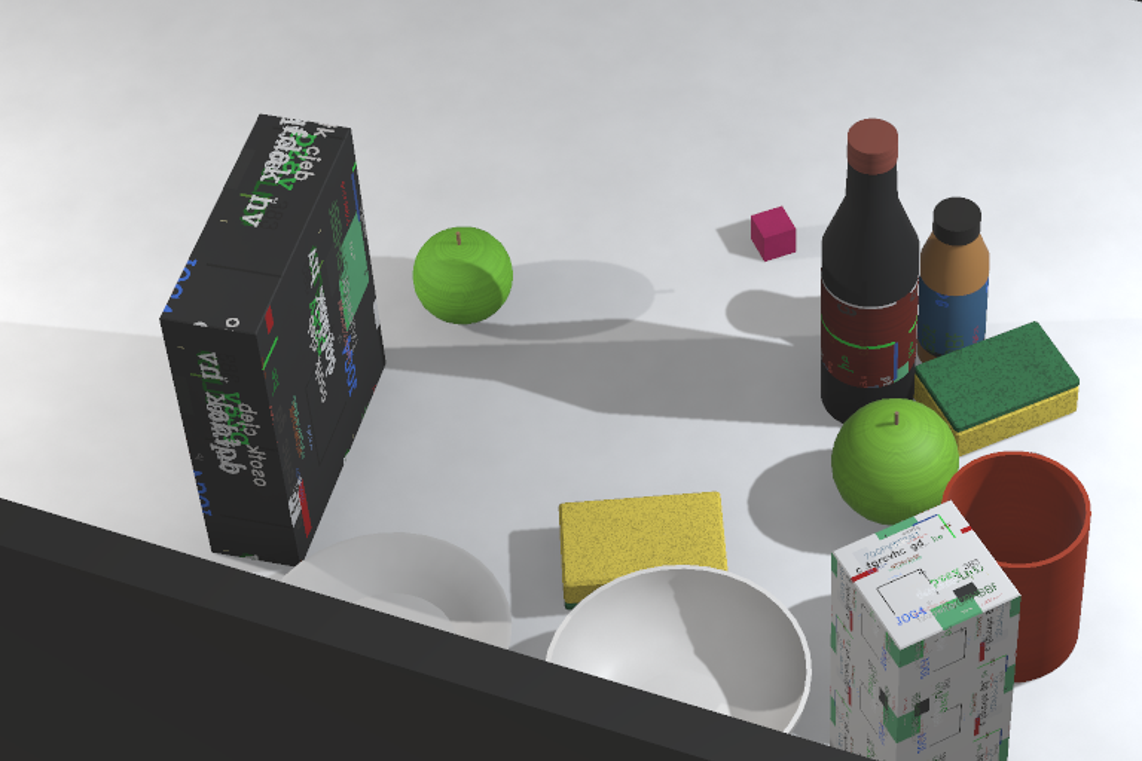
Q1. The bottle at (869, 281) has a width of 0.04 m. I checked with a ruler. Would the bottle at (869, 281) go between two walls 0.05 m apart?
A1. Yes.

